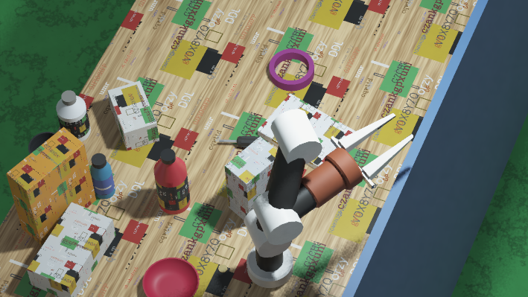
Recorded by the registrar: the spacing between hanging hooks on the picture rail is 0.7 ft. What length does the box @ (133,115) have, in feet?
about 0.4 ft

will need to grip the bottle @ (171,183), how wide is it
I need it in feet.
about 0.2 ft

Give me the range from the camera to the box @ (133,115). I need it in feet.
about 11.9 ft

